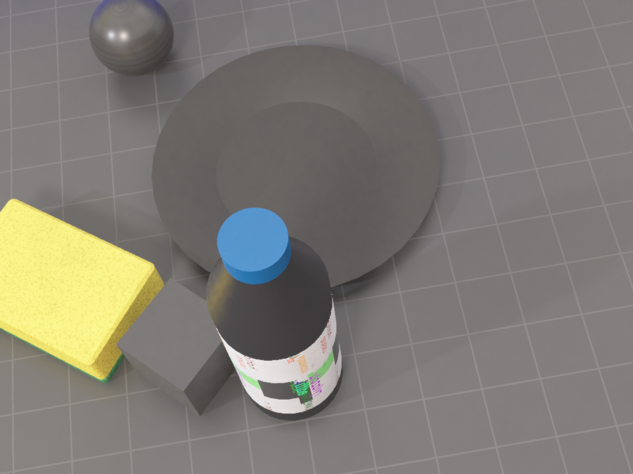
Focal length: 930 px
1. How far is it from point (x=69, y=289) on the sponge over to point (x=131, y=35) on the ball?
176 mm
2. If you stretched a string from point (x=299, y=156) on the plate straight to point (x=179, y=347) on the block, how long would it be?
164 mm
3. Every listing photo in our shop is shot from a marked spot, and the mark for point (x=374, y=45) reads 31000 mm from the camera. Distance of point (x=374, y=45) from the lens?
About 645 mm, going by the photo. Is 31000 mm a typo?
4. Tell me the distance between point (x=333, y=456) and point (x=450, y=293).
120 mm
